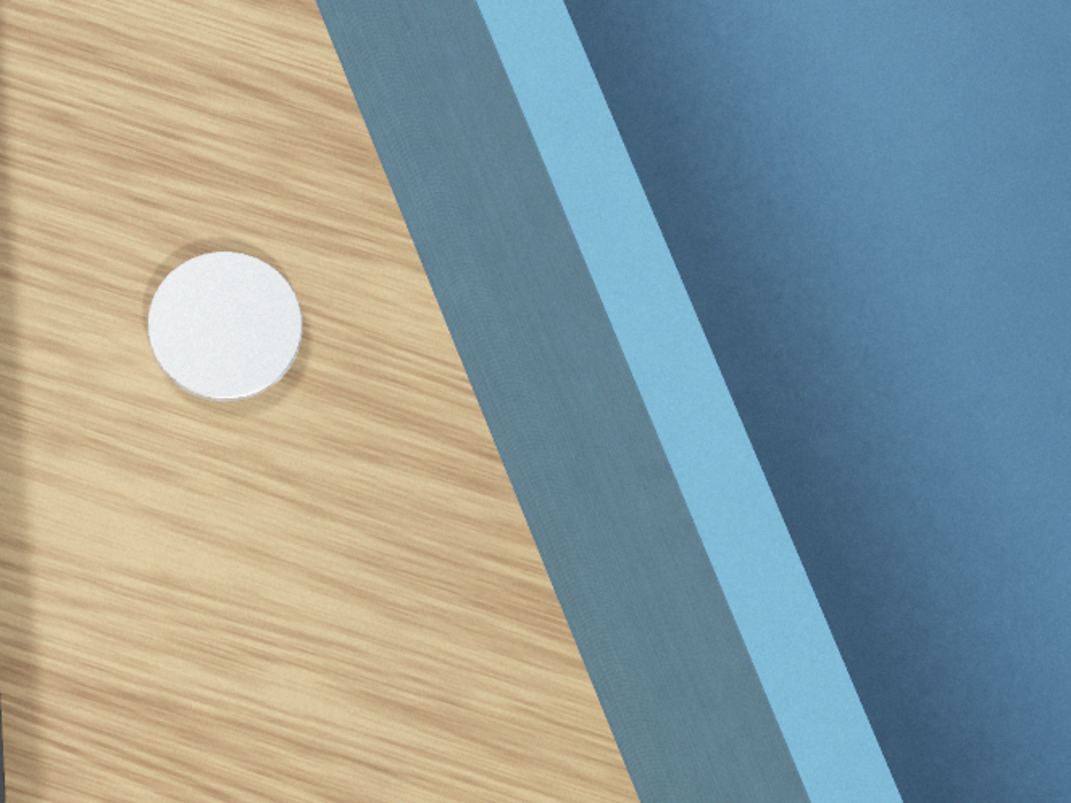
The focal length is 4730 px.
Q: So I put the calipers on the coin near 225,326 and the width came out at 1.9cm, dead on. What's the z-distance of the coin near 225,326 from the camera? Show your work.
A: True size = 1.9 cm (your figure)
Opposite edges: (147, 326), (300, 326)
Apparent size = 300 - 147 = 153 px
Distance from the camera = focal length * true size / apparent size = 4730 * 1.9 / 153 = 58.7 cm
